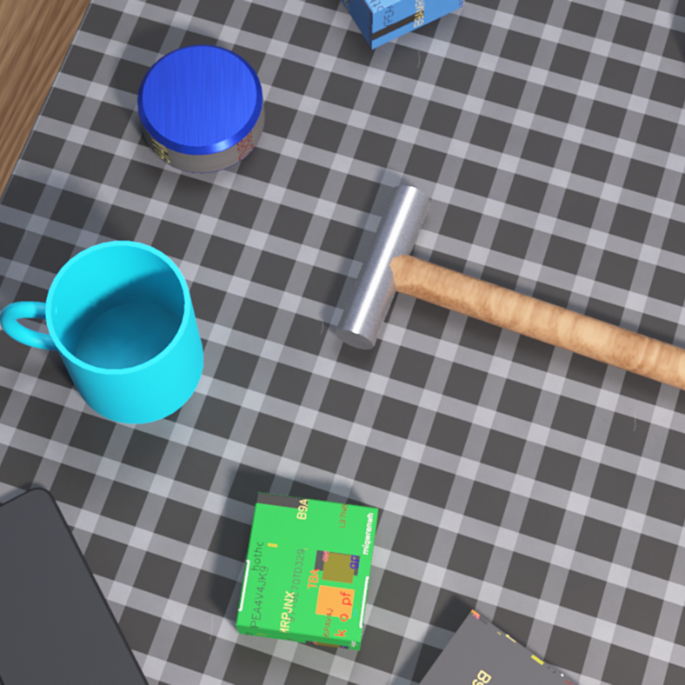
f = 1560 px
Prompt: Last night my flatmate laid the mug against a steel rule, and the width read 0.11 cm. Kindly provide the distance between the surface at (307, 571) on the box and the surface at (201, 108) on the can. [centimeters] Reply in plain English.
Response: Approximately 32.3 cm.

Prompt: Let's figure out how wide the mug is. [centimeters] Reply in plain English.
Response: Roughly 11.6 cm. The 0.11 cm figure must have the wrong number or unit.

